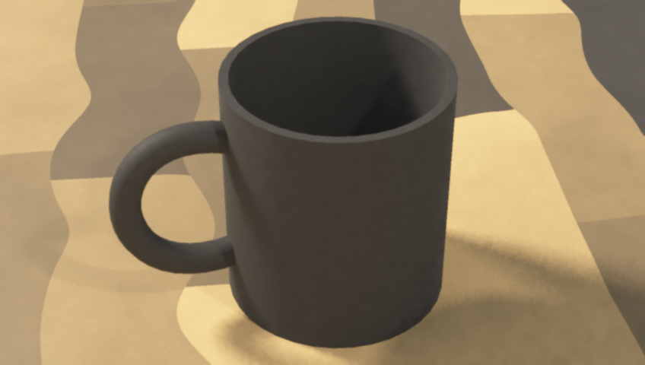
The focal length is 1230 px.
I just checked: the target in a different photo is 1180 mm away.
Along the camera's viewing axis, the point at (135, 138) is 481 mm out.
